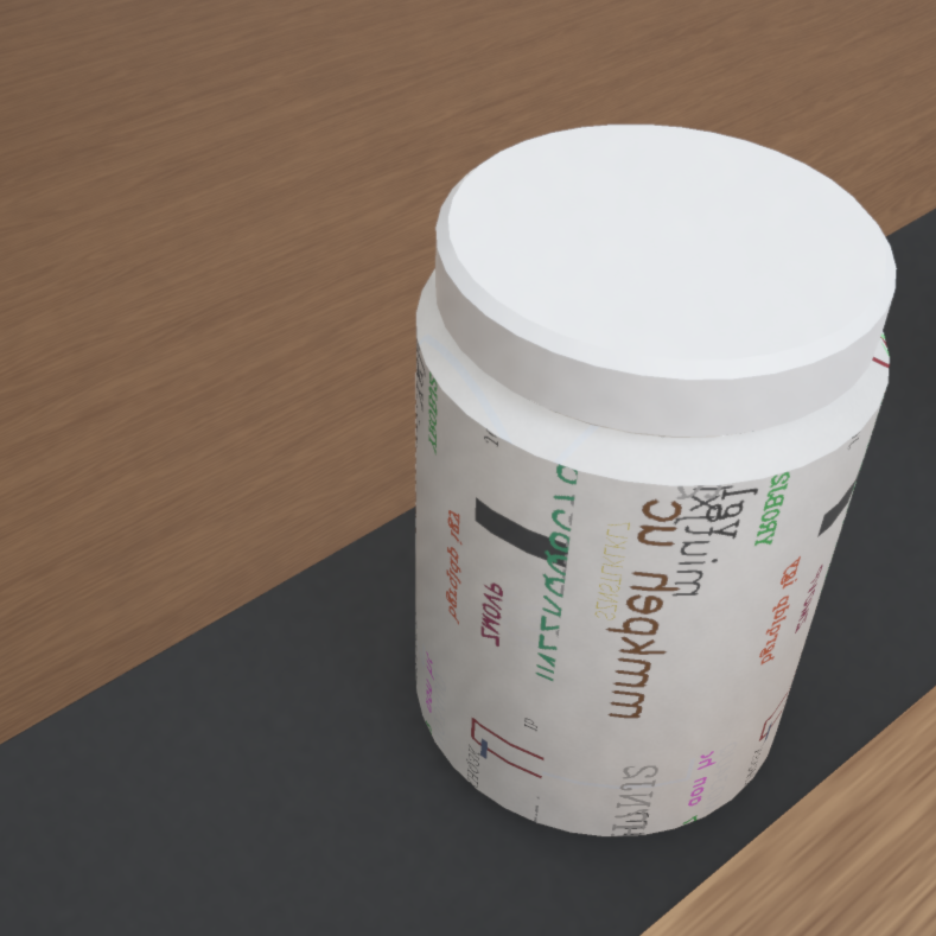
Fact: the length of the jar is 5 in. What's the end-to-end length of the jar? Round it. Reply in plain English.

The overall length of the jar works out to 5 in.

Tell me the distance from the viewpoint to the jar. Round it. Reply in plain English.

The camera is separated from the jar by 7 in.

